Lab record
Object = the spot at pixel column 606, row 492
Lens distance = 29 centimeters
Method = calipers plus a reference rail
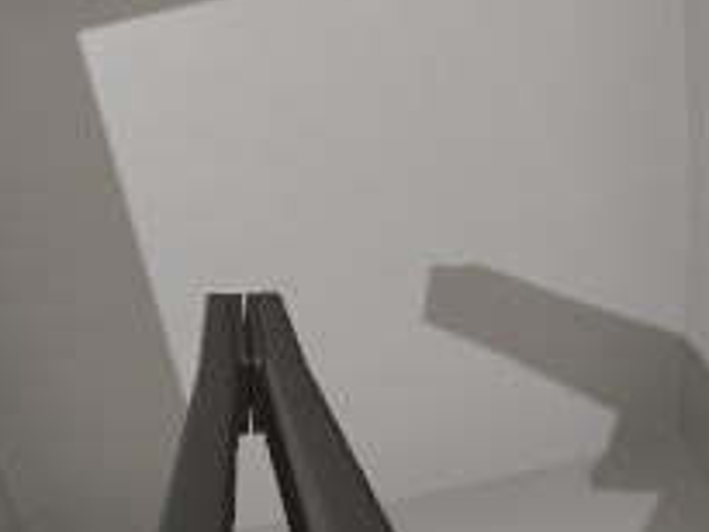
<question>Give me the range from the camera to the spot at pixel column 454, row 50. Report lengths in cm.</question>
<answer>23.4</answer>
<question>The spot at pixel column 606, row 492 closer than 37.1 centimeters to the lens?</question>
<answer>yes</answer>
